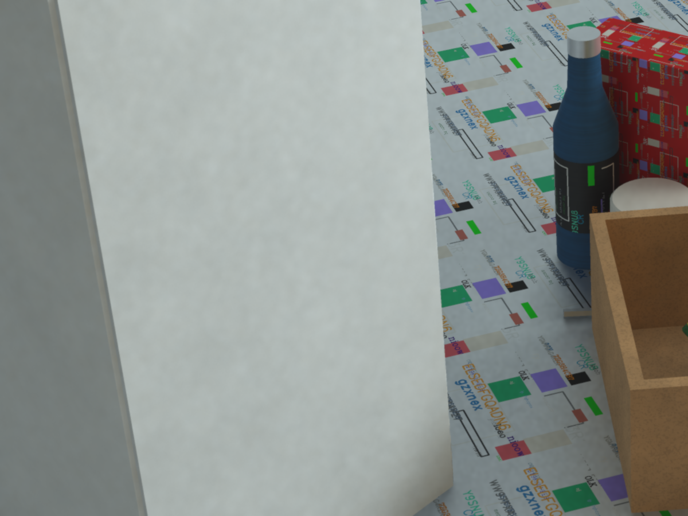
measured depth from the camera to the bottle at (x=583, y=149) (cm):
181
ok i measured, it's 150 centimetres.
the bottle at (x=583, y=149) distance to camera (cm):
150
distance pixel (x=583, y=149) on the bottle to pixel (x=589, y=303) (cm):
12
